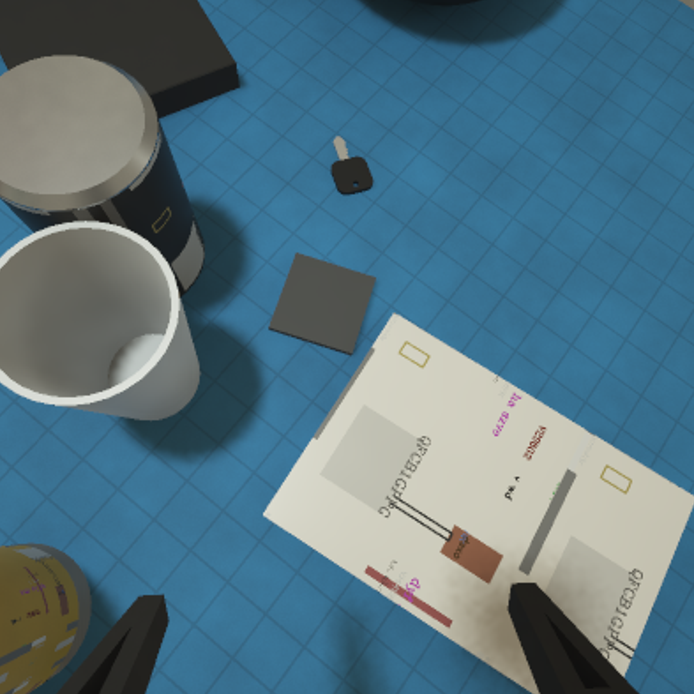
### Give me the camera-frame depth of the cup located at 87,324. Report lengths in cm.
25.1 centimeters

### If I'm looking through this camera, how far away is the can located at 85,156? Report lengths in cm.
20 centimeters

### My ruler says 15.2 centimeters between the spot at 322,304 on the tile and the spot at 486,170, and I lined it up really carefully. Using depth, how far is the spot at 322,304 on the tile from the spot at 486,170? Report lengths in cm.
15.2 centimeters

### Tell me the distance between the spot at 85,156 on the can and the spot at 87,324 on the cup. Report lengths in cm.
8.6 centimeters

